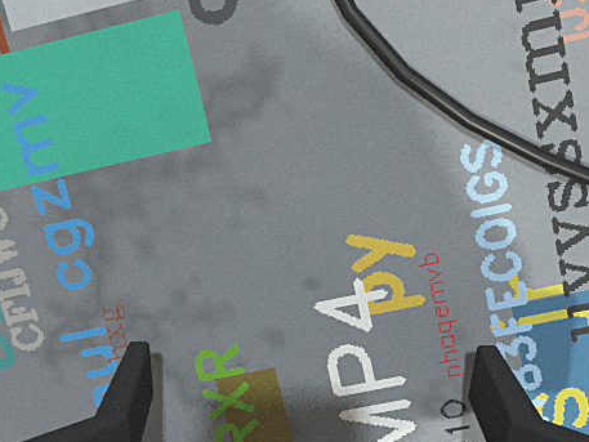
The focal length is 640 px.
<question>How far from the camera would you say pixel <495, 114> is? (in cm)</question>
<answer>Around 14.3 centimetres.</answer>
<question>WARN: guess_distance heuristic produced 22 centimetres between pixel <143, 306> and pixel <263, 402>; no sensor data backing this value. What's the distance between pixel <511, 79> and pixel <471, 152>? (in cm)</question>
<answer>Around 1.8 centimetres.</answer>
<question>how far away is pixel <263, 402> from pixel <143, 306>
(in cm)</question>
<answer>Around 3.8 centimetres.</answer>
